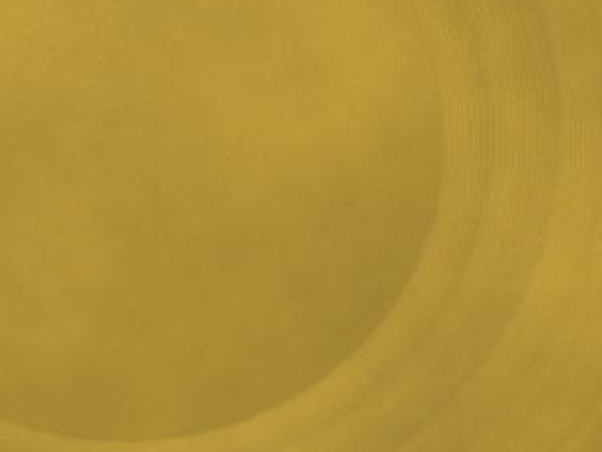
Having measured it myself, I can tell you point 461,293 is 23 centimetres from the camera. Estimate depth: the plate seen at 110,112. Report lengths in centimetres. 21.1 centimetres
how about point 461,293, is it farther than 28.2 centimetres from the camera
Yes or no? No
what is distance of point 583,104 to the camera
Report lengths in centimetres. 20.7 centimetres
